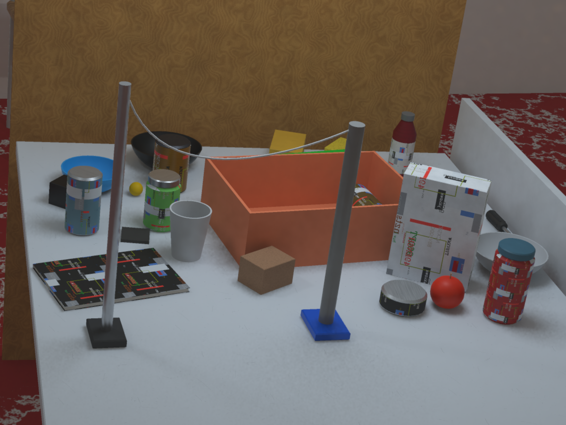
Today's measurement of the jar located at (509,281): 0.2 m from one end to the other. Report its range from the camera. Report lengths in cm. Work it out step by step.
Real span = 20.0 cm (your figure)
Endpoints: (499, 323), (519, 239)
Apparent span = sqrt((519 - 499)^2 + (323 - 239)^2) = 86 px
Focal length ≈ 1260 px
Depth = focal length * real span / apparent span = 1260 * 20.0 / 86 = 293.0 cm
